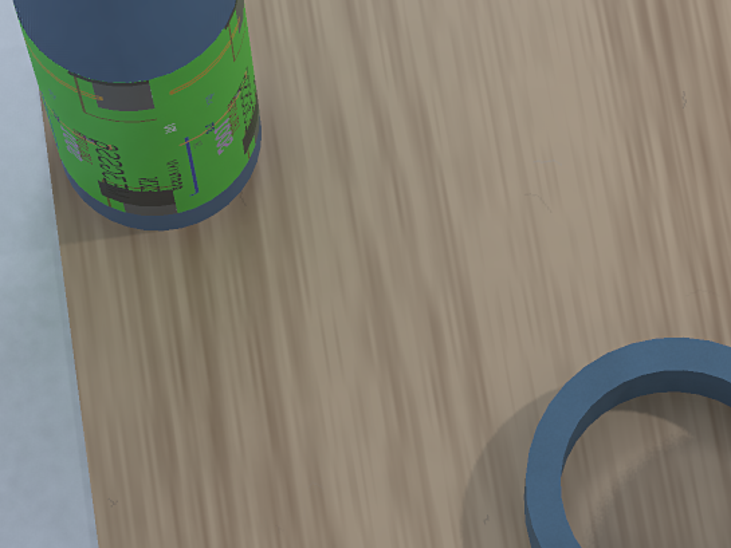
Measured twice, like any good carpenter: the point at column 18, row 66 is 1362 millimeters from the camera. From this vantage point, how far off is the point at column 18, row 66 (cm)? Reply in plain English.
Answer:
The depth is 136.2cm.
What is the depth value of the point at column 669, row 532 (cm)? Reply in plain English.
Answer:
That's 128.9cm.
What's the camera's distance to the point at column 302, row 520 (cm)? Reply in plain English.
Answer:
129.4cm from the camera.
